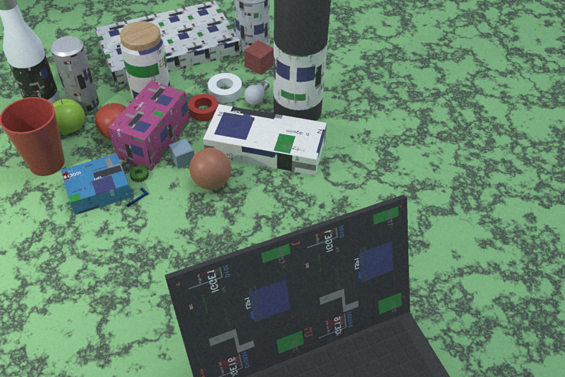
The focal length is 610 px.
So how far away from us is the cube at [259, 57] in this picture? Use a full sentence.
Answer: Measured from the camera, the cube at [259, 57] is 114.7 cm away.
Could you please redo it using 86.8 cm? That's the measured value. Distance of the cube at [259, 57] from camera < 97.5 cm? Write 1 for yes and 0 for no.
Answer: 1
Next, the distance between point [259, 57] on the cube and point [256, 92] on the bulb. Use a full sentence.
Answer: The distance from point [259, 57] on the cube to point [256, 92] on the bulb is 6.8 cm.
